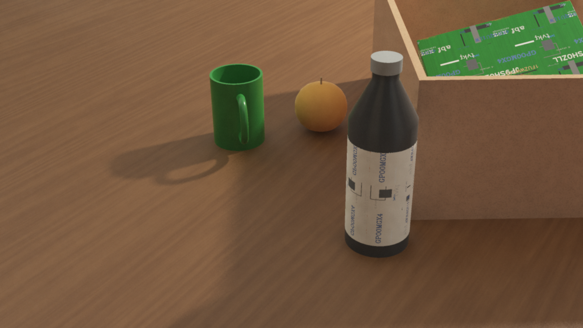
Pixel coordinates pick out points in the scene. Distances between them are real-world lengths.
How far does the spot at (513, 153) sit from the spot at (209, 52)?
25.5 inches.

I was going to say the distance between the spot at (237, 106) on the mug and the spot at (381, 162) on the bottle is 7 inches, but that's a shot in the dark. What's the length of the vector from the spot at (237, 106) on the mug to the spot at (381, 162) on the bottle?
11.2 inches.

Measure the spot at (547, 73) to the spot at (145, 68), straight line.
25.3 inches.

